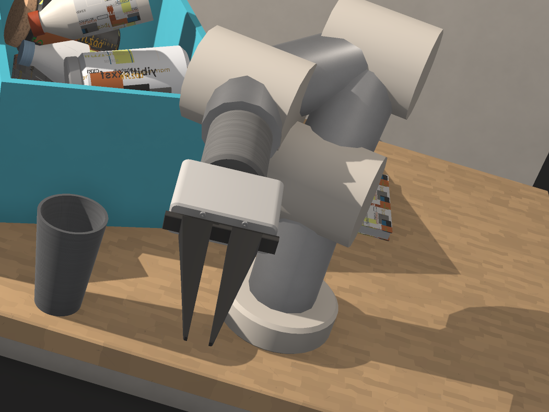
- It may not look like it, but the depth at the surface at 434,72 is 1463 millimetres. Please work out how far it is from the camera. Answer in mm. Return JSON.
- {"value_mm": 1463}
